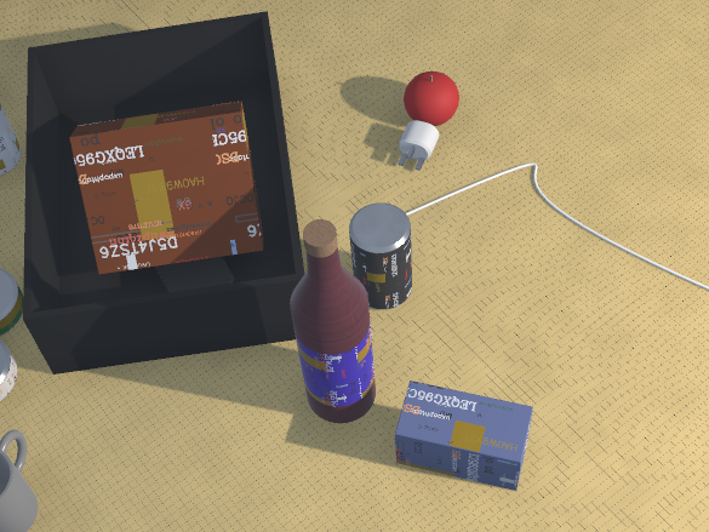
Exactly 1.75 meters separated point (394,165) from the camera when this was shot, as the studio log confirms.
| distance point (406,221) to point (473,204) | 0.22 meters |
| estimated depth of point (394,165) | 1.75 meters |
